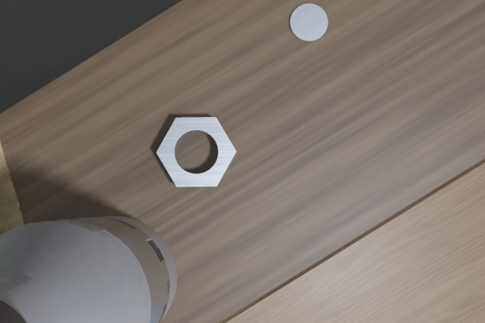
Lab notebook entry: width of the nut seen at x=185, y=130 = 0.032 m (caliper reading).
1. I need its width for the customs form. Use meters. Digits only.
0.032
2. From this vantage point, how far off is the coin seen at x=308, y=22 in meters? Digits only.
0.411
